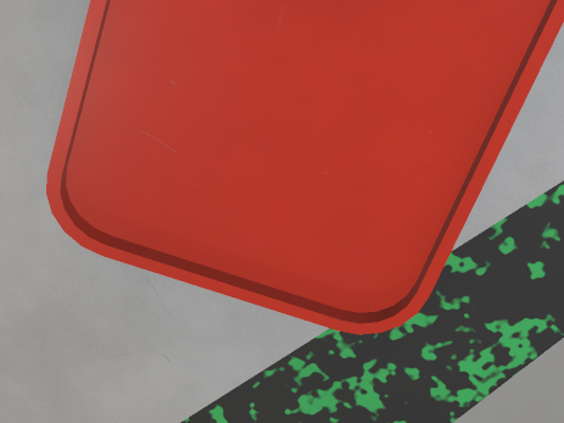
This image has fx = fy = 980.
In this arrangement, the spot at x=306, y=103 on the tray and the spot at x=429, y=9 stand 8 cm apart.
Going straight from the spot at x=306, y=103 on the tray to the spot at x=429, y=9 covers 8 cm.
